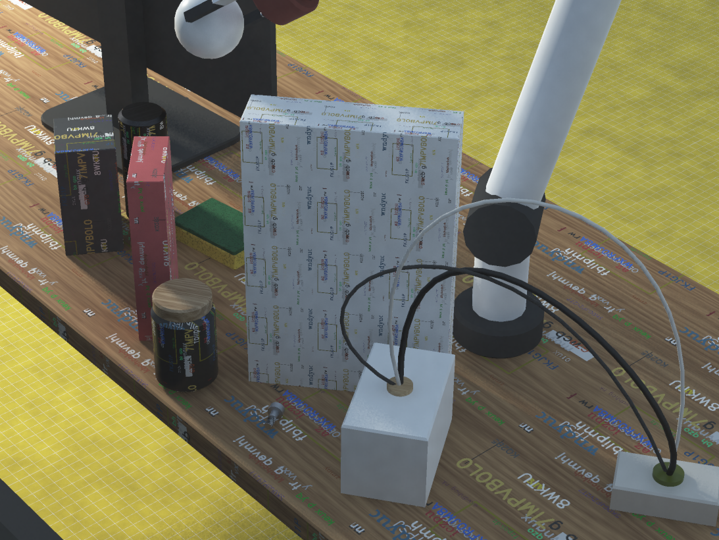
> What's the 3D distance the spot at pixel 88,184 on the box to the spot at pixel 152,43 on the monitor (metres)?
0.26
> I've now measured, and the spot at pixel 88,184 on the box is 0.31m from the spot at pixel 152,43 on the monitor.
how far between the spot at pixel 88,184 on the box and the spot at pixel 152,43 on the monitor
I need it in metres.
0.31
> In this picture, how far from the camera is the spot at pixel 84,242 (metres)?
2.2
